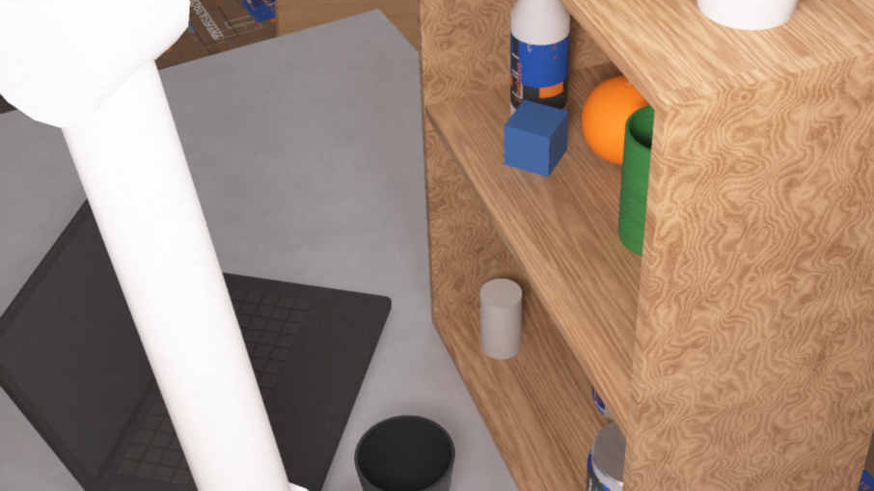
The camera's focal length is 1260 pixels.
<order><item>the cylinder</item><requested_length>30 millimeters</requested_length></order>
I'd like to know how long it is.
87 millimeters

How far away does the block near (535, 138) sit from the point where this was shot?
1104 millimeters

